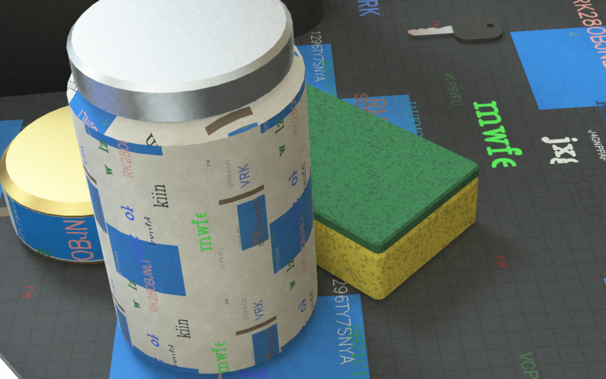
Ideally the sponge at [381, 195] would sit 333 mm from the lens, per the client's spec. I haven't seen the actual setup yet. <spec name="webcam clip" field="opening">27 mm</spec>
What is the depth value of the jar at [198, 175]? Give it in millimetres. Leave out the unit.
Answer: 344
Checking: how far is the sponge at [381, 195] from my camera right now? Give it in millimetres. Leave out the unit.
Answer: 440
